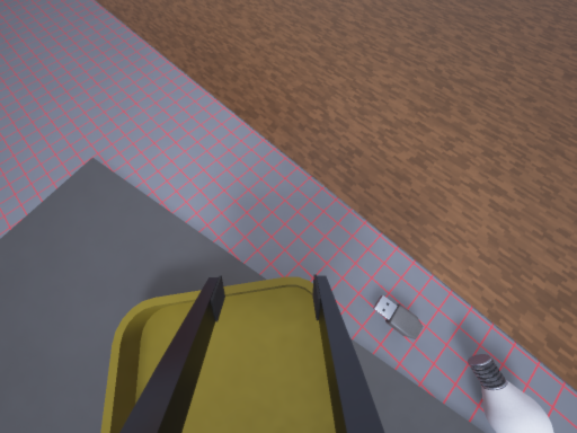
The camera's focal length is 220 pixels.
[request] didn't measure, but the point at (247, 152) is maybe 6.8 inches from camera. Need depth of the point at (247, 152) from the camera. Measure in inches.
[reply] 8.8
